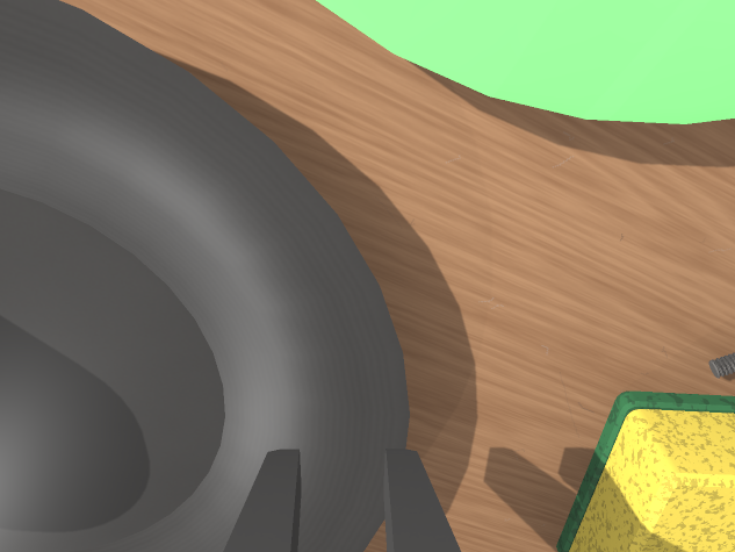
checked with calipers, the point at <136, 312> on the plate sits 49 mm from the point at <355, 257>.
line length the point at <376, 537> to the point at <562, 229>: 99 mm
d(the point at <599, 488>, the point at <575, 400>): 24 mm
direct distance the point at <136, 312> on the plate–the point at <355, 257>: 49 mm
